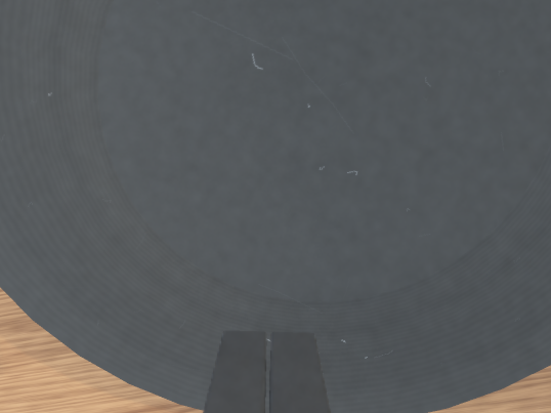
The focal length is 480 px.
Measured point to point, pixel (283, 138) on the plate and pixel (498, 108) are 6.1 cm apart.
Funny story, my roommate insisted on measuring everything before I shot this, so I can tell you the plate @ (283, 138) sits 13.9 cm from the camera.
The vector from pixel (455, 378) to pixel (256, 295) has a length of 7.6 cm.
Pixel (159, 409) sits 19.7 cm from the camera.
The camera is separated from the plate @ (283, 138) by 13.9 cm.
